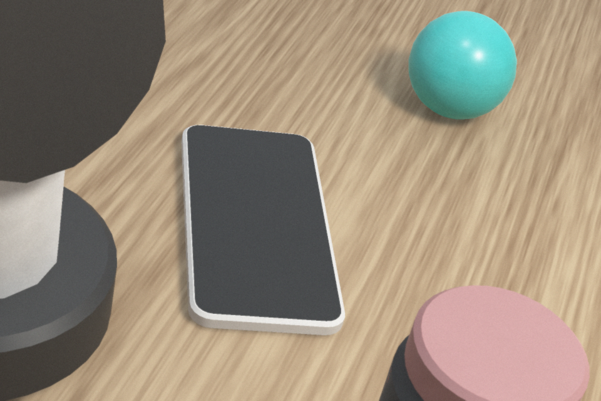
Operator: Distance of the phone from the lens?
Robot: 21.7 inches
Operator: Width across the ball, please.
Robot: 2.3 inches
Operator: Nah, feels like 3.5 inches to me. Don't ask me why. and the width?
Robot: 2.3 inches
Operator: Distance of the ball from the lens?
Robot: 25.1 inches
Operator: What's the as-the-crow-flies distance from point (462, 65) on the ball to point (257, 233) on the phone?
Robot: 6.4 inches
